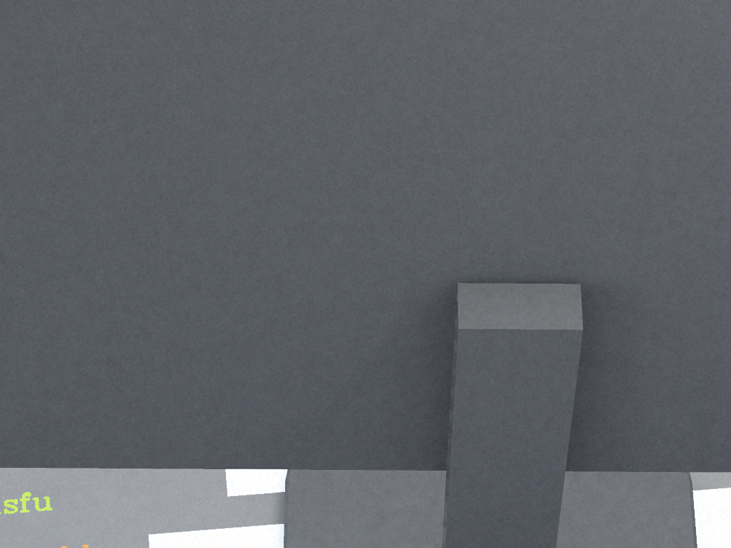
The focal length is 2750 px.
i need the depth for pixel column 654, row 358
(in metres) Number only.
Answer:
1.279
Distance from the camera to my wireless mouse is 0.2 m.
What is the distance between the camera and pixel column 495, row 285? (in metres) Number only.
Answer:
1.228
